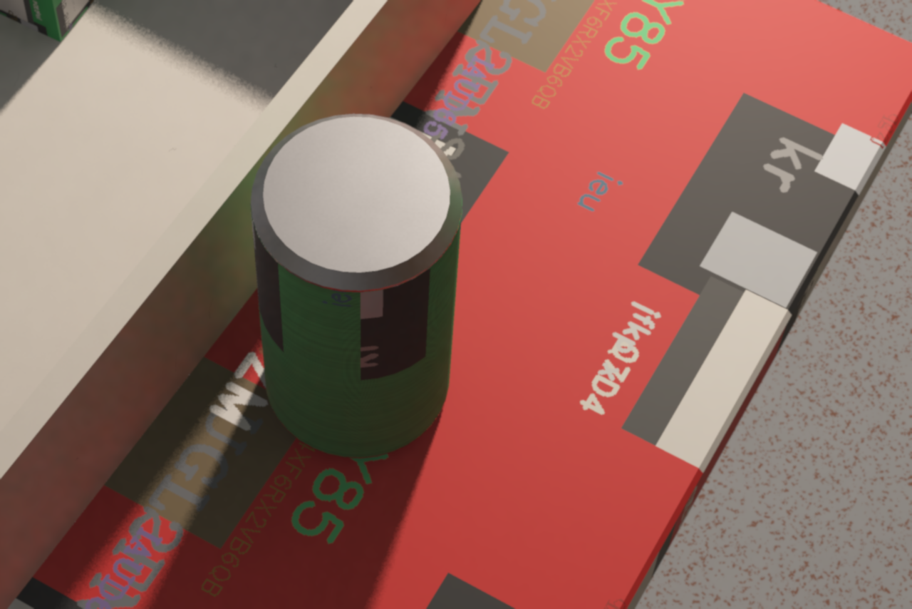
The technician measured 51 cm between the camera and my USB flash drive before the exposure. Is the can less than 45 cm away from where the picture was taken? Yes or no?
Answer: no
